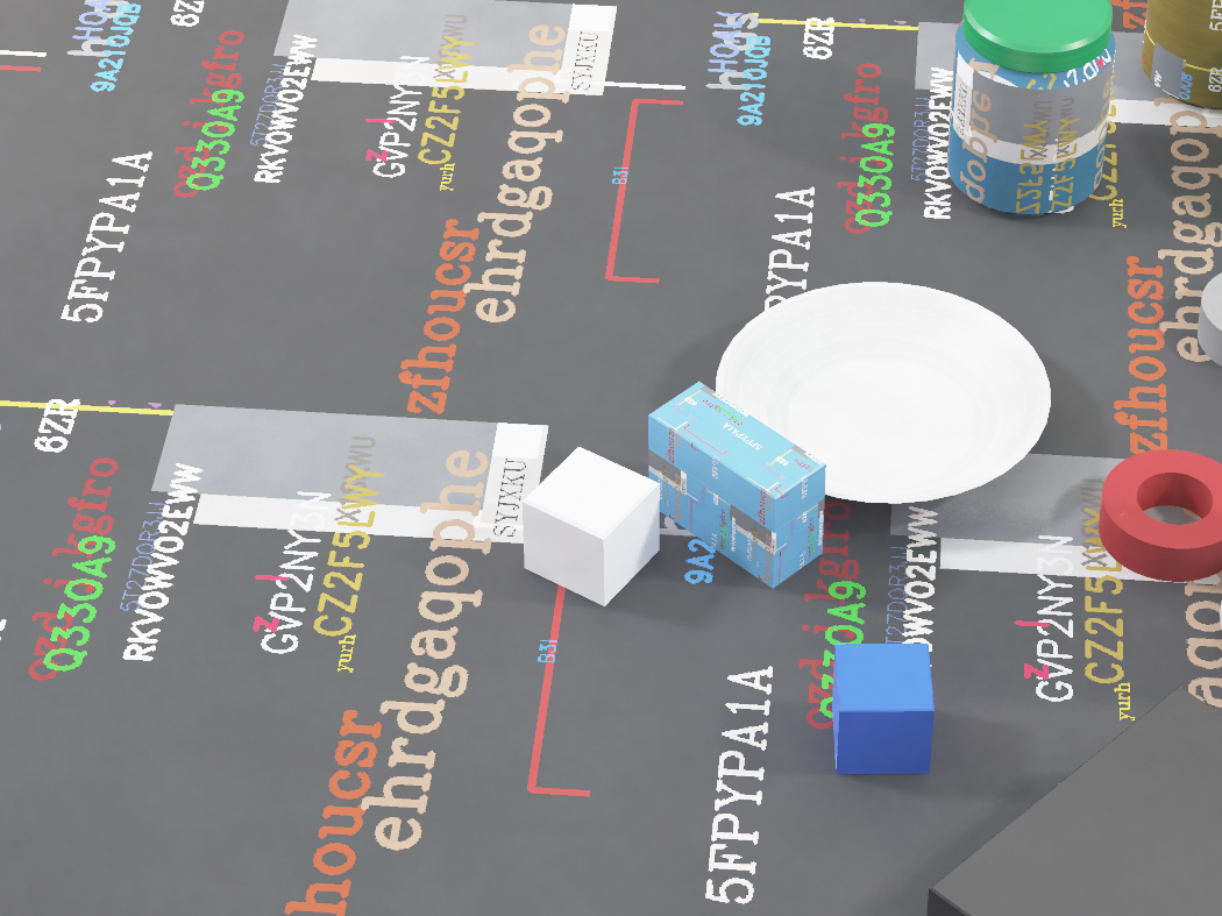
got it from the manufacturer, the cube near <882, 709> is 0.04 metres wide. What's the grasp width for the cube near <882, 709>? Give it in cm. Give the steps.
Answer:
Real size ≈ 4.0 cm (given)
There's nothing to calculate: the width is 4.0 cm.
